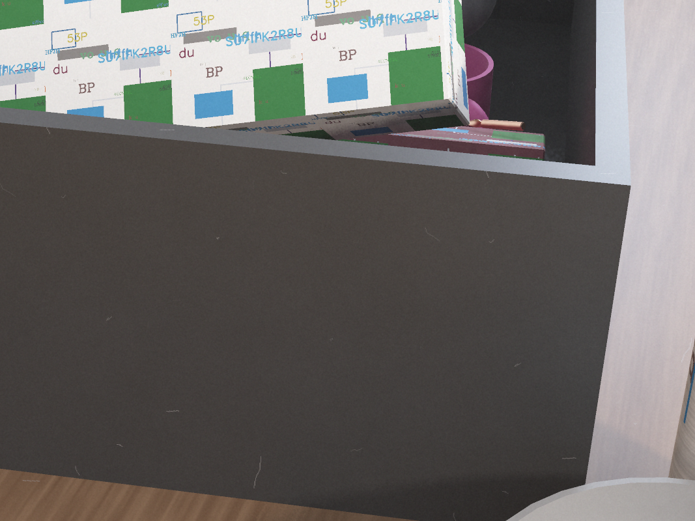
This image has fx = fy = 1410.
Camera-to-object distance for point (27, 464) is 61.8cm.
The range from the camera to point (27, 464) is 61.8cm.
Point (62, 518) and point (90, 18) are 24cm apart.
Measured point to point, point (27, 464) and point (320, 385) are 14.3cm apart.
